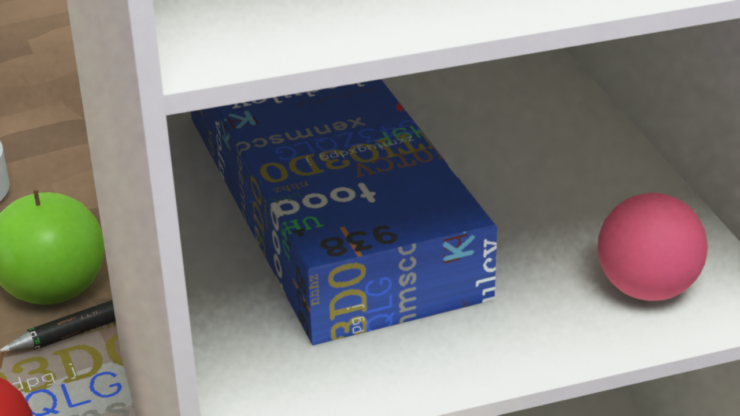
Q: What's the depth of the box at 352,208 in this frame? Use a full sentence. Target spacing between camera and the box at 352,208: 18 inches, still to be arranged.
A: The scene depth at the box at 352,208 is 22.5 inches.
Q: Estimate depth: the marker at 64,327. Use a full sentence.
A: Measured from the camera, the marker at 64,327 is 31.8 inches away.
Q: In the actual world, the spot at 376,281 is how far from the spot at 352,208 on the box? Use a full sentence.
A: Measured point to point, the spot at 352,208 on the box and the spot at 376,281 are 1.4 inches apart.
